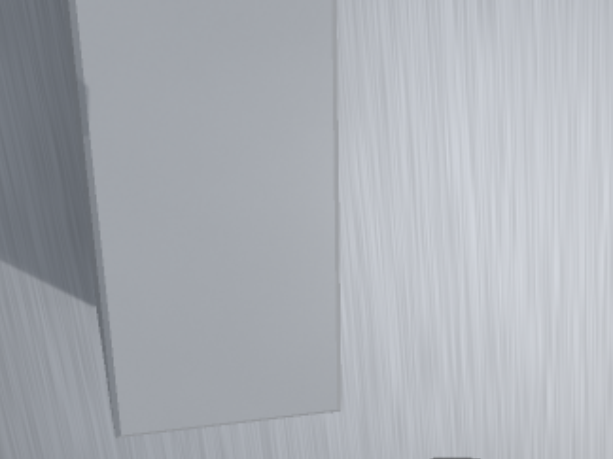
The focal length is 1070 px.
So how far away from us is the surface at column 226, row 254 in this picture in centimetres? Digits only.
19.2
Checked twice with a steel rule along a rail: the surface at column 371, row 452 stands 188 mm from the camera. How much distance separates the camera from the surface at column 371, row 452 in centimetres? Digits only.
18.8
